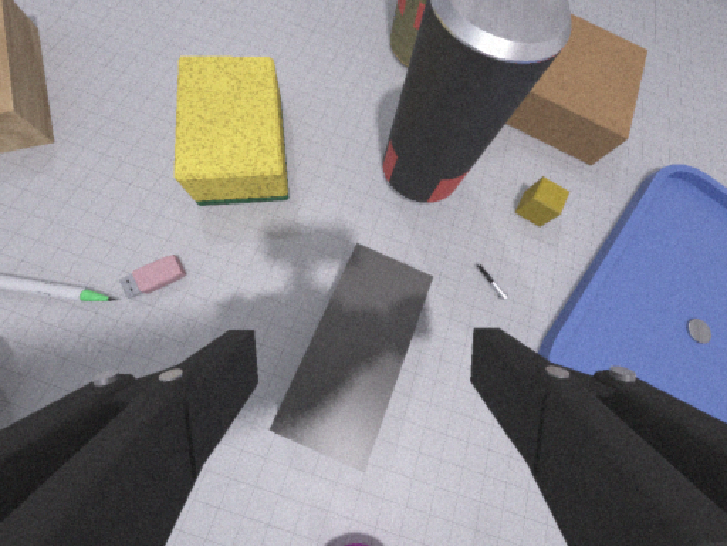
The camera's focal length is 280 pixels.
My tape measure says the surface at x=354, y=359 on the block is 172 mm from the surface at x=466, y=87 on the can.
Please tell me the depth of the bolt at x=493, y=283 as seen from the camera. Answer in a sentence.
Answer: Along the camera's viewing axis, the bolt at x=493, y=283 is 244 mm out.
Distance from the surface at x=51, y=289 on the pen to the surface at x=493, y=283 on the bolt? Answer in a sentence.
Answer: The direct distance between the surface at x=493, y=283 on the bolt and the surface at x=51, y=289 on the pen works out to 336 mm.
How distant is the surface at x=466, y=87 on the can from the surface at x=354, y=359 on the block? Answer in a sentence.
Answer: A string stretched from the surface at x=354, y=359 on the block to the surface at x=466, y=87 on the can would measure 172 mm.
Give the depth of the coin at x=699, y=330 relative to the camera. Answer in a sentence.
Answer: The coin at x=699, y=330 sits 254 mm from the camera.
